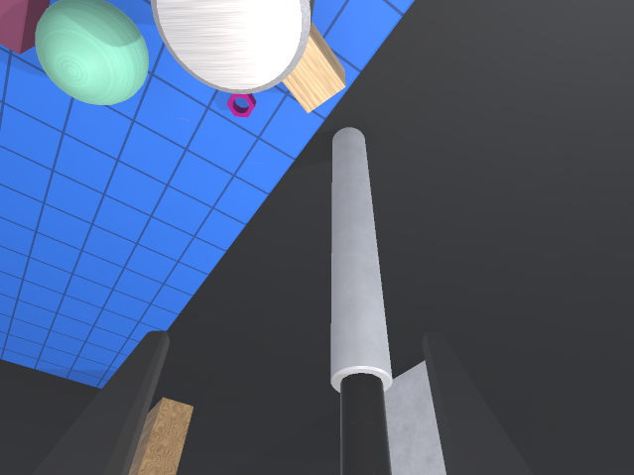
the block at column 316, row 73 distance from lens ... 0.275 m
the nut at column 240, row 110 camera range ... 0.325 m
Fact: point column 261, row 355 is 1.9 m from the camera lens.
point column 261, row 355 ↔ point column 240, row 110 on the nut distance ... 1.714 m
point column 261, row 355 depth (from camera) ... 1.9 m
